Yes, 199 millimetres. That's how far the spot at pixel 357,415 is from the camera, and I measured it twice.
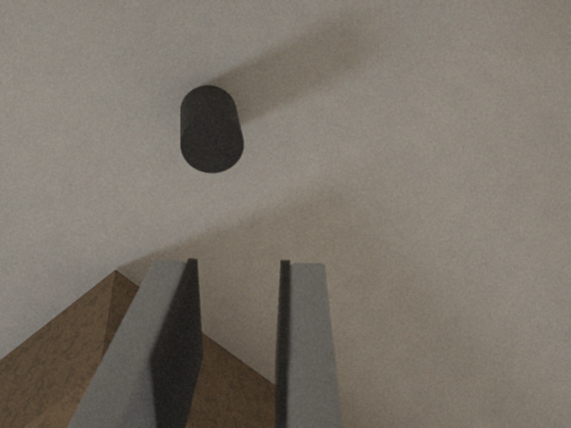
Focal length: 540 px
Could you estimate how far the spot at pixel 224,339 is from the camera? 166 millimetres
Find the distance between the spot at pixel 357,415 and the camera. 199 millimetres
